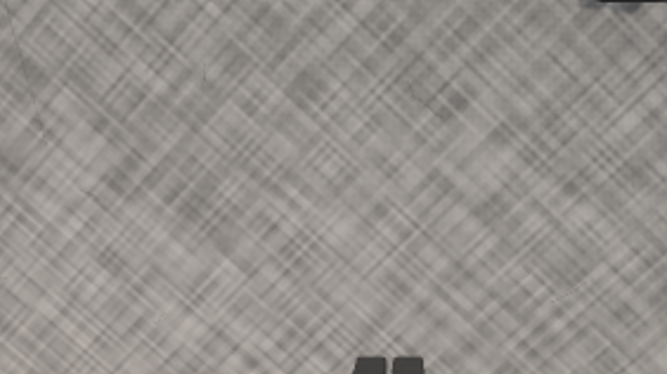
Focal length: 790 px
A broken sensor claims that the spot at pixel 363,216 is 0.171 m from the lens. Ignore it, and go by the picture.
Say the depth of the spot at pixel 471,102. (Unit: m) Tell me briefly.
It's roughly 0.157 m from the lens.
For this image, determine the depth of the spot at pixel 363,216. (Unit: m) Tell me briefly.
I'd say 0.17 m.
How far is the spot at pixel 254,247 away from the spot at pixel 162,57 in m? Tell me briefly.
My estimate is 0.044 m.
